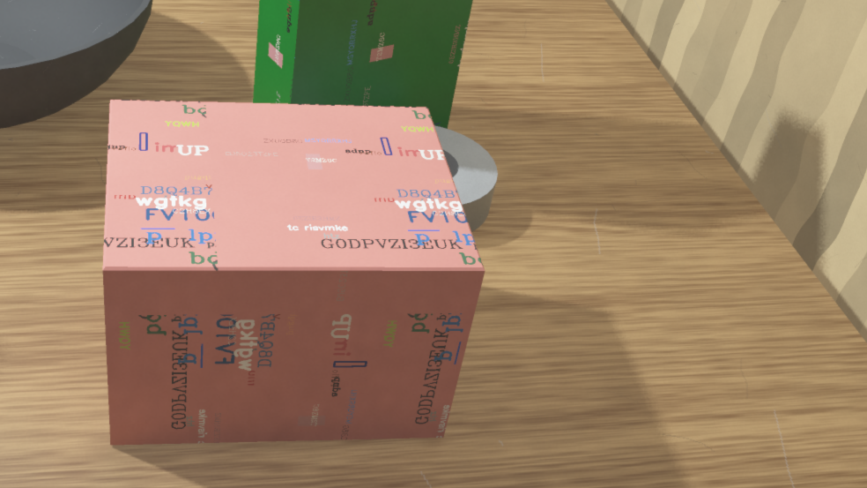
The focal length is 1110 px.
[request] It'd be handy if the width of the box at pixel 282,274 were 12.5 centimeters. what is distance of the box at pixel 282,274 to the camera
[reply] I'd estimate 35.1 centimeters.
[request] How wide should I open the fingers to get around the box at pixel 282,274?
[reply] Around 12.1 centimeters across.
